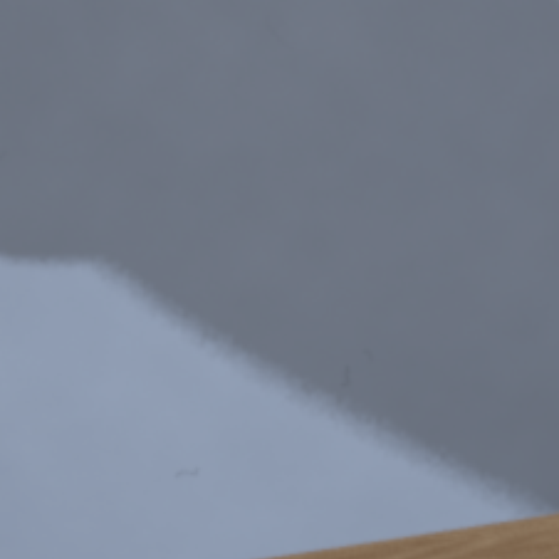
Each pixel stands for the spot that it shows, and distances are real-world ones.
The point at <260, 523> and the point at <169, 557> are 31 mm apart.
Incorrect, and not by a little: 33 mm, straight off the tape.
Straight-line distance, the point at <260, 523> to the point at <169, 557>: 33 mm.
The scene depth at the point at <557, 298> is 205 mm.
